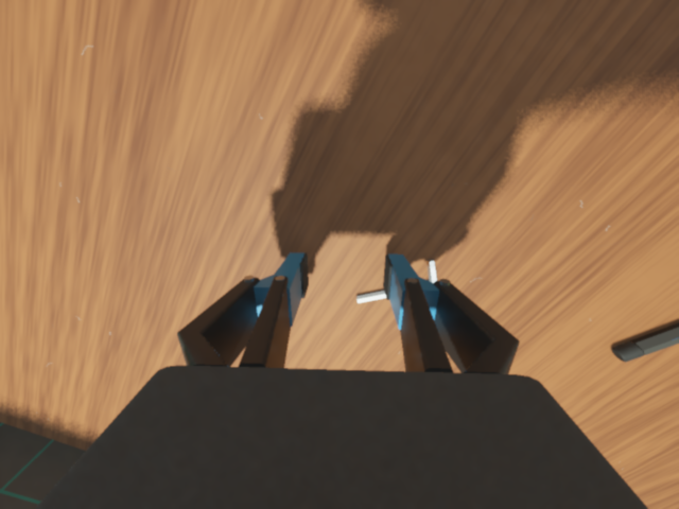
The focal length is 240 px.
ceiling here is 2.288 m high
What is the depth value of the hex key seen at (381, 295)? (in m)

0.17 m from the camera.

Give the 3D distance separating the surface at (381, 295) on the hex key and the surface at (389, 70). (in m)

0.131 m

